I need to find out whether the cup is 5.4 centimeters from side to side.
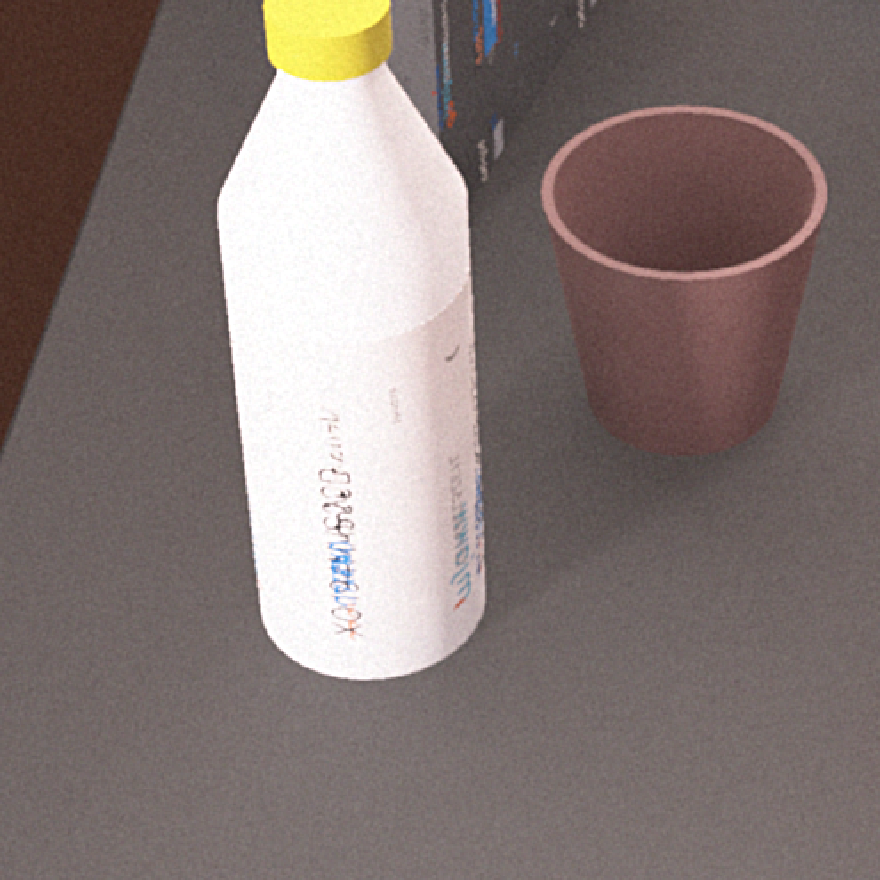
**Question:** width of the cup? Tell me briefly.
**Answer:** Edge to edge, the cup spans 7.2 centimeters.

